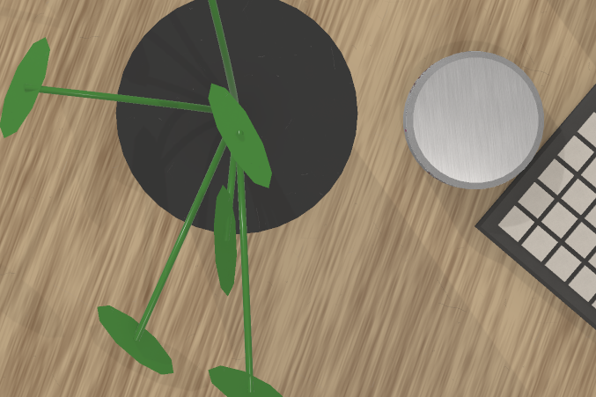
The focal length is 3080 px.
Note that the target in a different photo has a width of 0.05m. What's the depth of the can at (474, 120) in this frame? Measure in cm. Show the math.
True size ≈ 8.6 cm
Endpoints: (403, 120), (543, 120)
Apparent size = 543 − 403 = 140 px
Distance from the camera = focal length × true size / apparent size = 3080 × 8.6 / 140 = 189.2 cm
